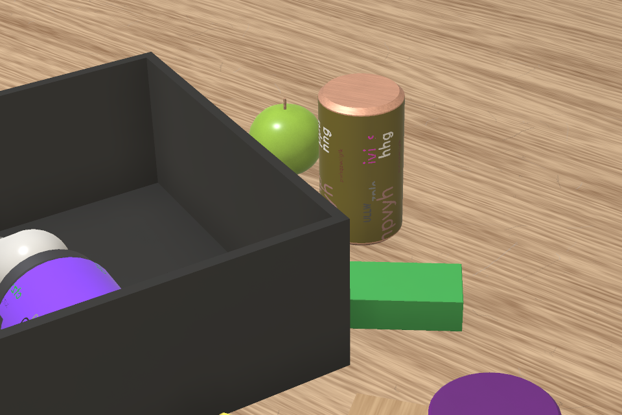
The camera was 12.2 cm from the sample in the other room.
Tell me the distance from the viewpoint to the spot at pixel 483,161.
The spot at pixel 483,161 sits about 115.9 cm away.
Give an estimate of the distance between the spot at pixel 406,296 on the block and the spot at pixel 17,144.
I get 33.3 cm.
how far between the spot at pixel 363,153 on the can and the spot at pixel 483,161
Straight line: 19.3 cm.
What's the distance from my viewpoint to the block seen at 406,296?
Maybe 94.6 cm.
